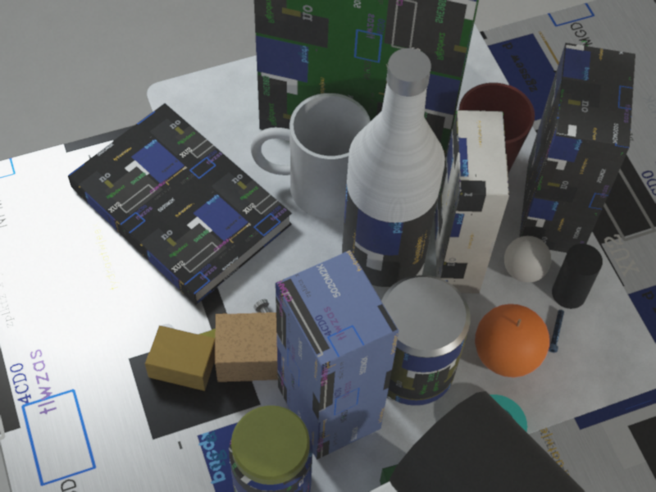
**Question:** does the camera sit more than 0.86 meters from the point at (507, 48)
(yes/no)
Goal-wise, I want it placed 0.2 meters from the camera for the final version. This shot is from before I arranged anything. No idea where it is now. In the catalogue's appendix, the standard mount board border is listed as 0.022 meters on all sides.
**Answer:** yes

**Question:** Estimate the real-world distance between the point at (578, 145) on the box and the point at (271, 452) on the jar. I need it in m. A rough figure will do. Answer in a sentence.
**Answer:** Going straight from the point at (578, 145) on the box to the point at (271, 452) on the jar covers 0.35 meters.

